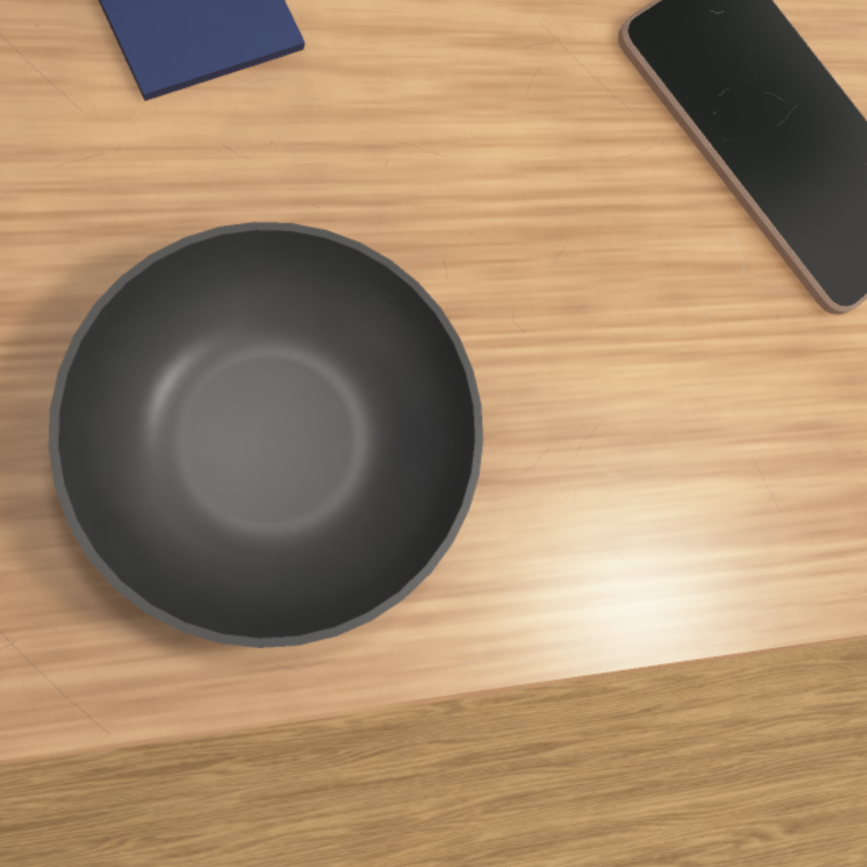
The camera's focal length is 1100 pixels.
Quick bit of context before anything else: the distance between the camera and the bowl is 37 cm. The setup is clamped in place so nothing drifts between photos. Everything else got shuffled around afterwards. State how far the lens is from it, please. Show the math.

Depth ~ 37.0 cm, as given
So the depth is 37.0 cm.
